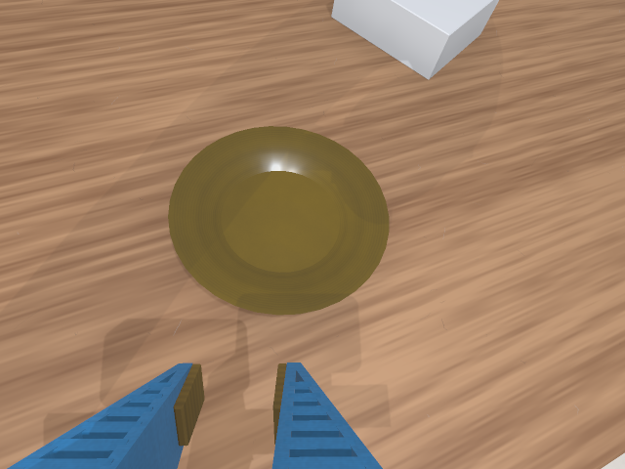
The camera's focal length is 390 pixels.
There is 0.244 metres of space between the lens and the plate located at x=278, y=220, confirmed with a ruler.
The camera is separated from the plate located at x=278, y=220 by 0.244 metres.
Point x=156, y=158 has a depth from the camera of 0.258 metres.
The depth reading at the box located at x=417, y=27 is 0.309 metres.
